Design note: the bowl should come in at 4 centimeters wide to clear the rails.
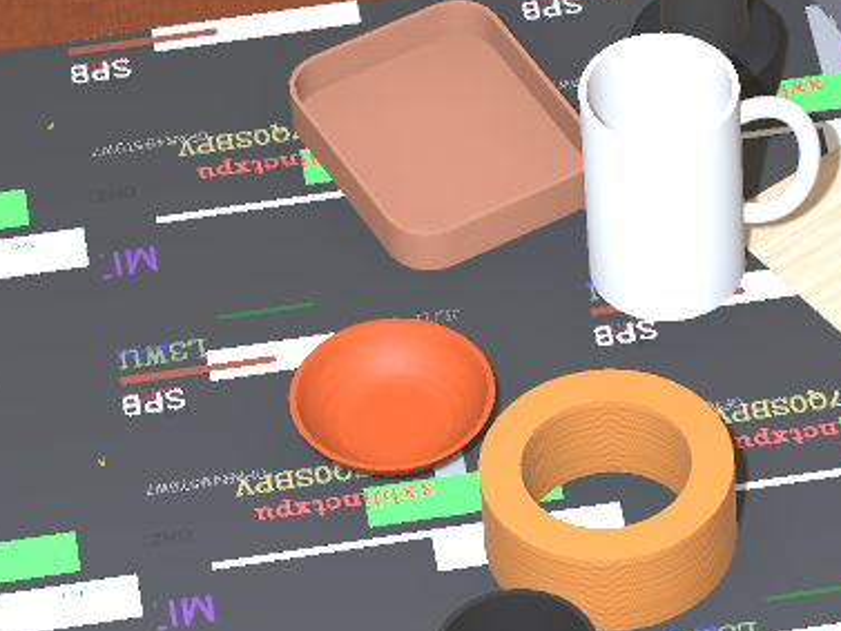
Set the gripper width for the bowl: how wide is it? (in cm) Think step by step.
Distance from the camera ~ 311.7 cm
Opposite edges: (291, 396), (494, 396)
Size in pixels = 494 - 291 = 203 px
Focal length ~ 6900 px
Physical size = distance from the camera * size in pixels / focal length = 311.7 * 203 / 6900 = 9.2 cm
